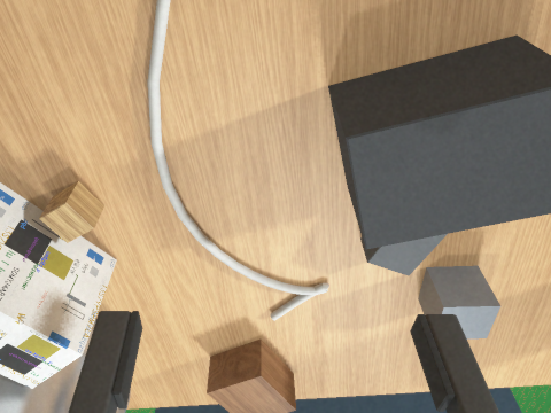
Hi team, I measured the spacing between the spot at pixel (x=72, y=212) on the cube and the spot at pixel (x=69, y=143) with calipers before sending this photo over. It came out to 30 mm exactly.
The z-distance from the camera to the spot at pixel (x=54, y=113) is 174 mm.
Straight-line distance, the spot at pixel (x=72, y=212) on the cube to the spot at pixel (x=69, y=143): 30 mm.
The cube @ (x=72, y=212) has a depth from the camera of 184 mm.
